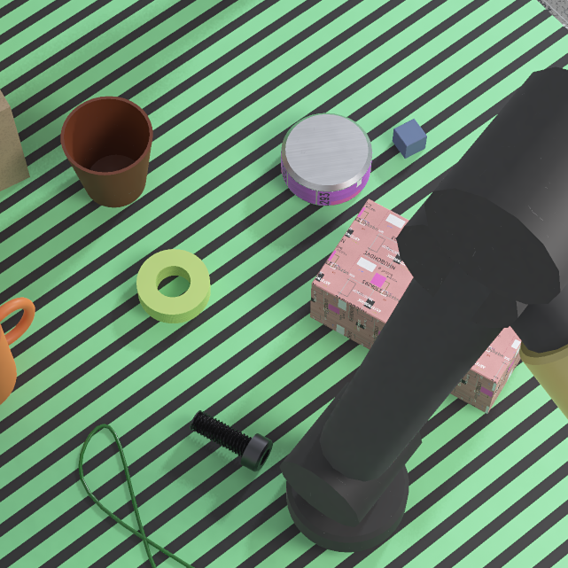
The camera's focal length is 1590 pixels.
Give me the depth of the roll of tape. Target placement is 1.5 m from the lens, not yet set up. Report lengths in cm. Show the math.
Real size ~ 6.6 cm
Edge pixels: (136, 286), (209, 286)
Size in the image = 209 - 136 = 73 px
Depth = focal length * real size / size in the image = 1590 * 6.6 / 73 = 143.8 cm
